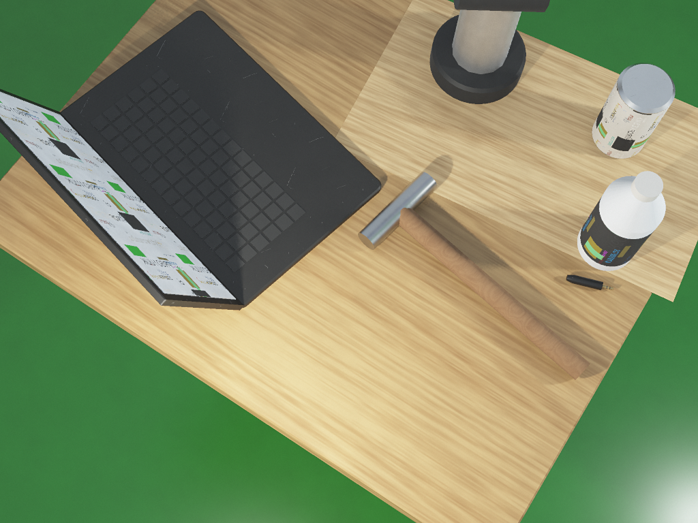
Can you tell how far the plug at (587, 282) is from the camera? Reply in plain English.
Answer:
The camera is separated from the plug at (587, 282) by 1209 mm.
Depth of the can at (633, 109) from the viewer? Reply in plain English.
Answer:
The z-distance from the camera to the can at (633, 109) is 1169 mm.
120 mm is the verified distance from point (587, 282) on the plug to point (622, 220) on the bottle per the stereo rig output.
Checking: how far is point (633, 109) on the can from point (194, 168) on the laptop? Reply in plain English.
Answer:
Point (633, 109) on the can and point (194, 168) on the laptop are 514 mm apart.
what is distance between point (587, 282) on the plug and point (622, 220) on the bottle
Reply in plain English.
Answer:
As the crow flies, point (587, 282) on the plug to point (622, 220) on the bottle is 120 mm.
